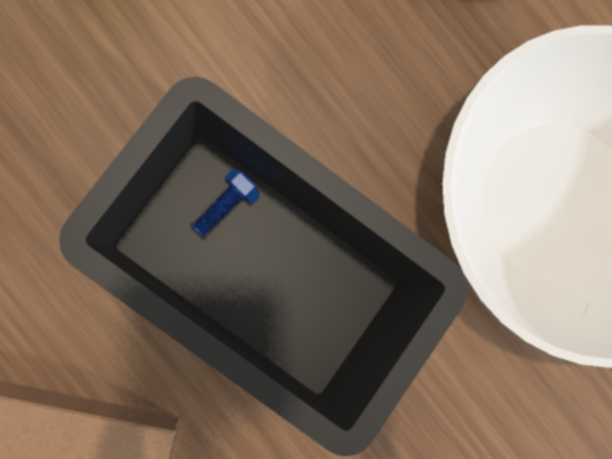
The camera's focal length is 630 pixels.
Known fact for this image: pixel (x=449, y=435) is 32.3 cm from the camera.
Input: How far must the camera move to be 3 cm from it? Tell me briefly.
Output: Going by the figure you gave, it's 29.3 cm.
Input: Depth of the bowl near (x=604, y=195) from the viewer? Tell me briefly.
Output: The camera is 33.6 cm from the bowl near (x=604, y=195).
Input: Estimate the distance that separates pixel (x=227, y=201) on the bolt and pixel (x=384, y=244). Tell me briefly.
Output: Straight line: 8.3 cm.
